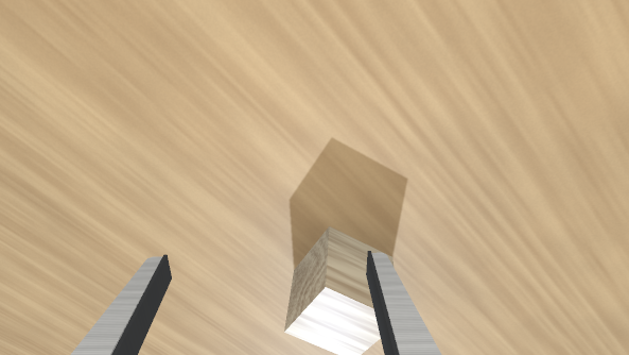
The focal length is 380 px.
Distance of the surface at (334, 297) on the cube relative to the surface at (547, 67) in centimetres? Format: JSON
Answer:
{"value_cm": 10.6}
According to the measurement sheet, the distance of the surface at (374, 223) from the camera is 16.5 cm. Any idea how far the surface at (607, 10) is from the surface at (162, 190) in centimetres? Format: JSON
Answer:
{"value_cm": 16.9}
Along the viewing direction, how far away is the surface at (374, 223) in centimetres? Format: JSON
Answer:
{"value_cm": 16.5}
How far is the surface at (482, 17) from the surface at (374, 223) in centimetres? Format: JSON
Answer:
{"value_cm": 8.7}
